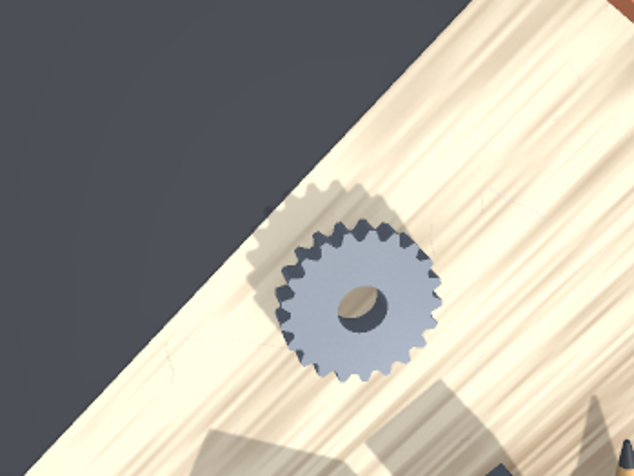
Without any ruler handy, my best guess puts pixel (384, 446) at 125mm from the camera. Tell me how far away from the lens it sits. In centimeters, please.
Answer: 17.4
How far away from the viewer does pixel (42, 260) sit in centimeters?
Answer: 14.1
